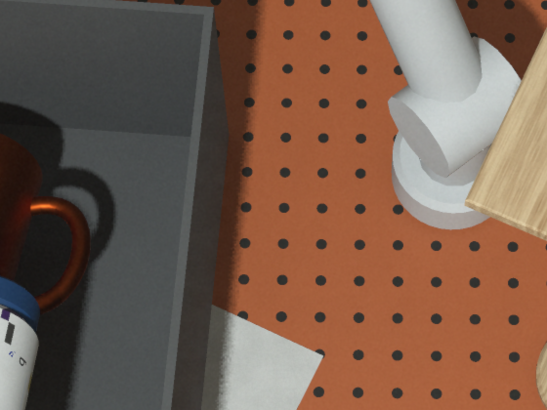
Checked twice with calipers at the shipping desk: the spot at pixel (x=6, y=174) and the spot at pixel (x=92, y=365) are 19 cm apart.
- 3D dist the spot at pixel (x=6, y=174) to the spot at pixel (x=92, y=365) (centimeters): 19
